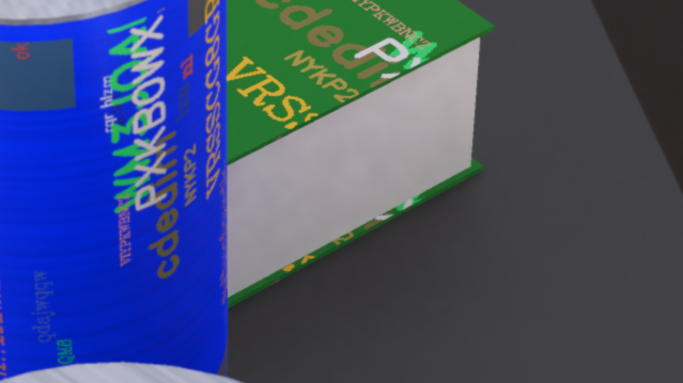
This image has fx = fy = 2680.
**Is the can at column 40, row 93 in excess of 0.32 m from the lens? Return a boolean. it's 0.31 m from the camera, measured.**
false

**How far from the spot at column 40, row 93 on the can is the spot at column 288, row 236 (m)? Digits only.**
0.13

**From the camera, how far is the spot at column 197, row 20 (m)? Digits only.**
0.32

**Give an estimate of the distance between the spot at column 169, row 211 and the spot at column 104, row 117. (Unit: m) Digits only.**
0.02

